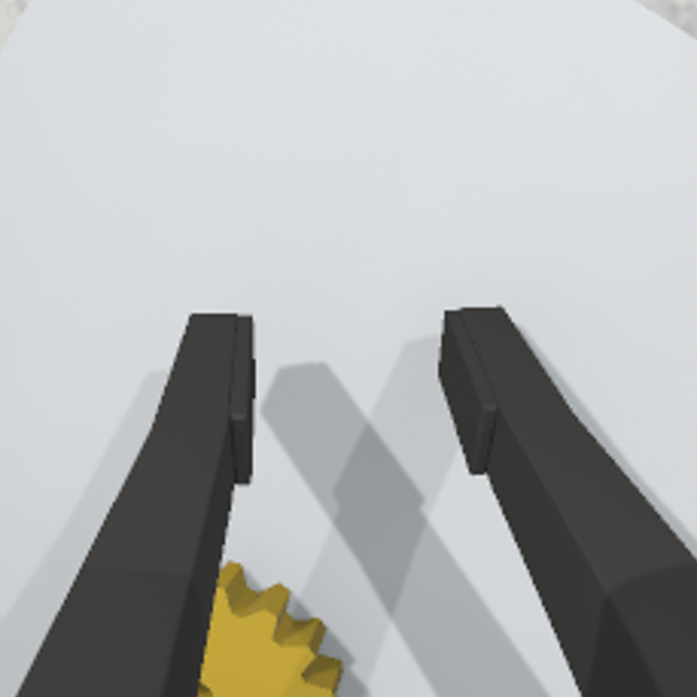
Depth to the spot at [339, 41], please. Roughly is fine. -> Relative to the camera, the spot at [339, 41] sits at a depth of 11 centimetres.
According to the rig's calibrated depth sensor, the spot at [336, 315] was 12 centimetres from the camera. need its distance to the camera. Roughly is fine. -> Relative to the camera, the spot at [336, 315] sits at a depth of 12 centimetres.
